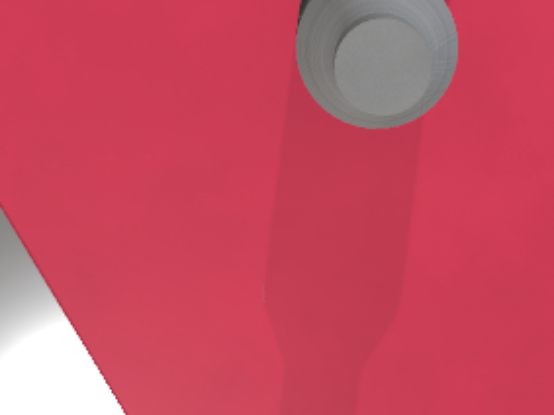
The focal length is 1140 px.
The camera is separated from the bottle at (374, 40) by 34.8 centimeters.
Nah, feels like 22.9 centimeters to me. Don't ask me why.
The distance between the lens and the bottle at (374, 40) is 34.8 centimeters.
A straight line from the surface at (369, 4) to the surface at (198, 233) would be 15.6 centimeters long.
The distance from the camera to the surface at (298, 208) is 48.1 centimeters.
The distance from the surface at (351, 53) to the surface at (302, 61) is 3.6 centimeters.
